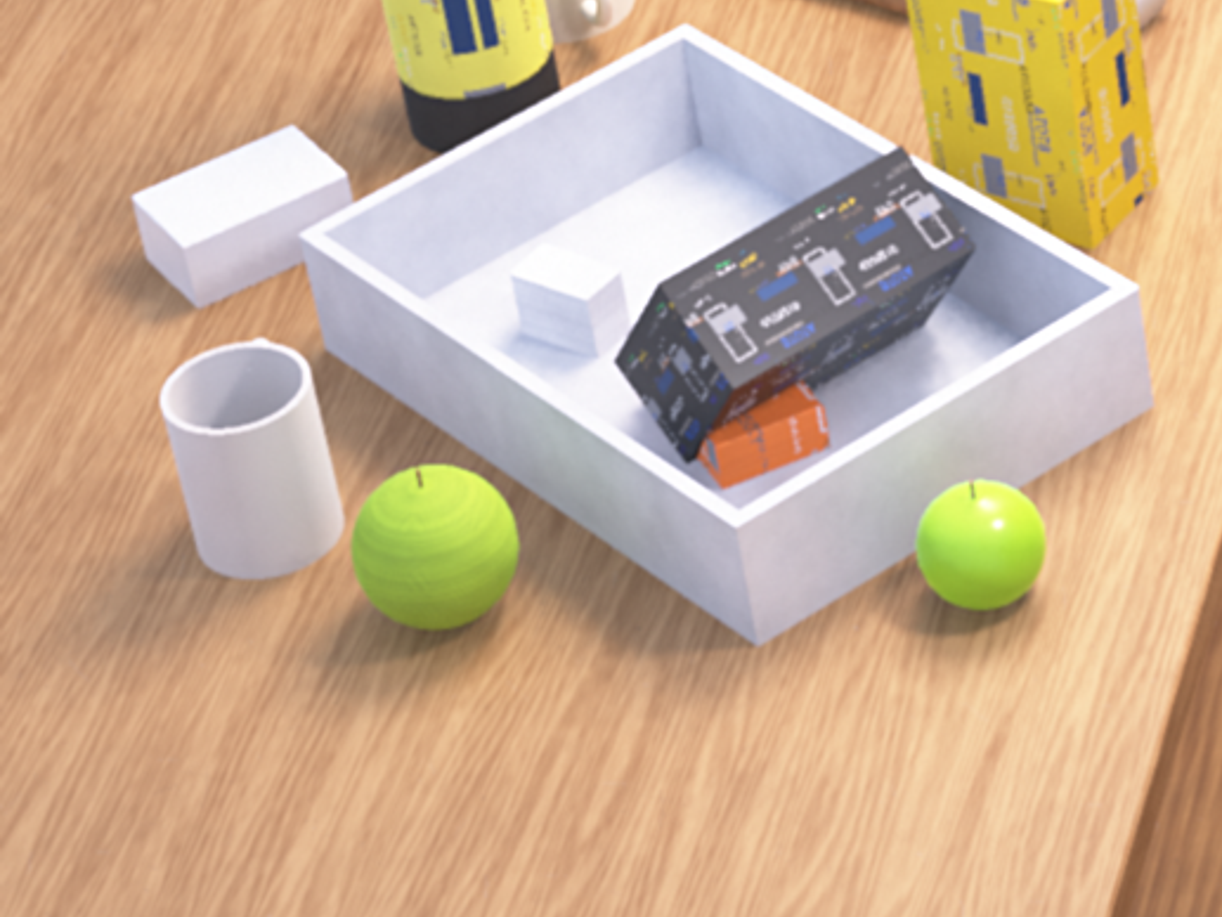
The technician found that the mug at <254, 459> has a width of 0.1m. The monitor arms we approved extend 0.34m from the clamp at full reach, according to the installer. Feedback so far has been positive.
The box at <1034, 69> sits 4.16m from the camera.
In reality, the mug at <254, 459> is 0.1m wide.
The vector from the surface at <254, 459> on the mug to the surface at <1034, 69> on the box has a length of 0.62m.
